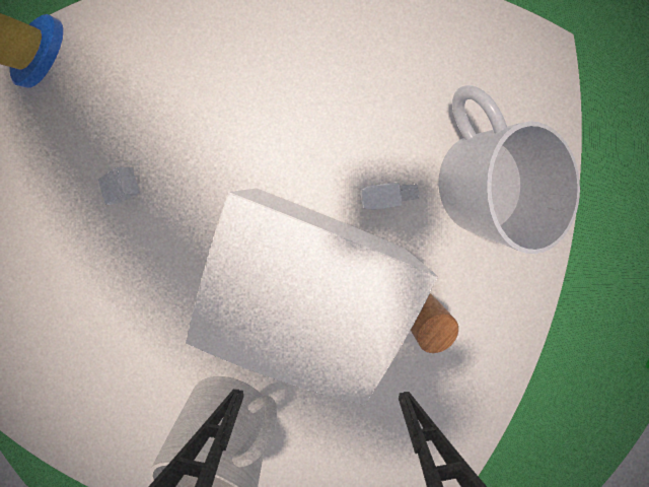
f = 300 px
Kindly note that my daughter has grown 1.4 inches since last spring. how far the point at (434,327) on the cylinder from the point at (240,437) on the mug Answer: Around 7 inches.
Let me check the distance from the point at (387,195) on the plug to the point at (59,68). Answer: Around 15 inches.
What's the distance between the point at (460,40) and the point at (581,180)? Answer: Around 56 inches.
